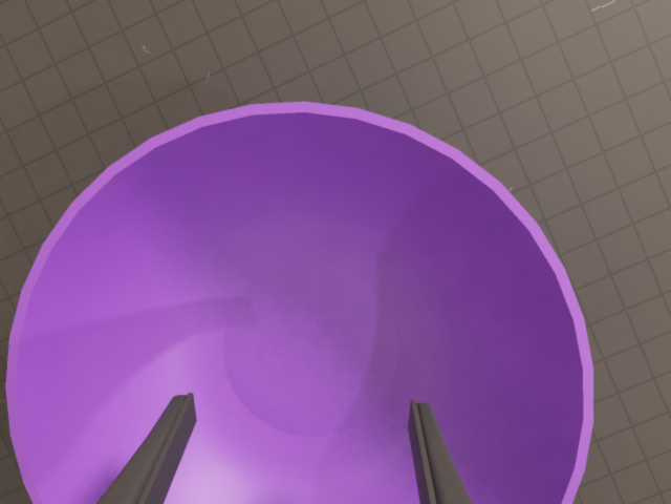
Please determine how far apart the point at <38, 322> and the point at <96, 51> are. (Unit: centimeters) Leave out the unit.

11.5

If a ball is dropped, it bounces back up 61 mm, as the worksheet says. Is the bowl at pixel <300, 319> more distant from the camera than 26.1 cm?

No.

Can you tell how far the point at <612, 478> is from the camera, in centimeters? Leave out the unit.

19.4

